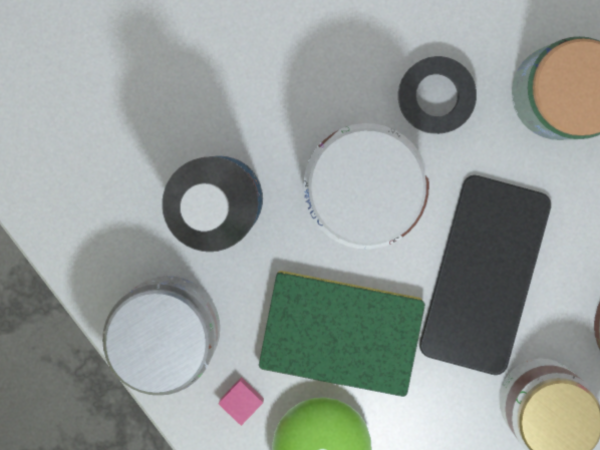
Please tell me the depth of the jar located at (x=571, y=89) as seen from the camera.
1150mm
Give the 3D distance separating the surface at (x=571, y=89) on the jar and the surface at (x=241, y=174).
233mm
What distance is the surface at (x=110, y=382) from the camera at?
2001mm
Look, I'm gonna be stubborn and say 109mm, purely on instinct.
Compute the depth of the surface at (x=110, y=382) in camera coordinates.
2001mm
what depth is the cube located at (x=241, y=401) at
1257mm
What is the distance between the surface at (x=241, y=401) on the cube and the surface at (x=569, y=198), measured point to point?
290mm
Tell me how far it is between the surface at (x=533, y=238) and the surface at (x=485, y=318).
70mm
